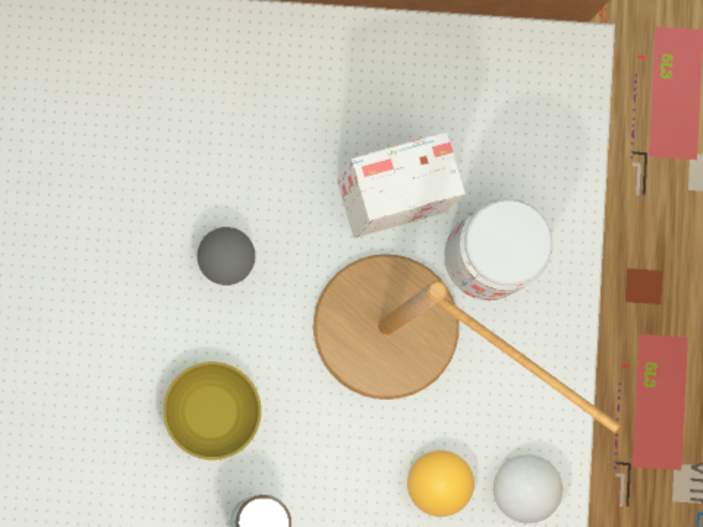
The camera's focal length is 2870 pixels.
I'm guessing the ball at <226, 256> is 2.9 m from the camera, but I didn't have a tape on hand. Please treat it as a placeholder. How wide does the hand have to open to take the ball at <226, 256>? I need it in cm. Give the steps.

Distance: about 279.0 cm
Edges: (206, 276), (246, 235)
Size in the image = sqrt((246 - 206)^2 + (276 - 235)^2) = 57 px
Actual size = distance * size in the image / focal length = 279.0 * 57 / 2870 = 5.5 cm
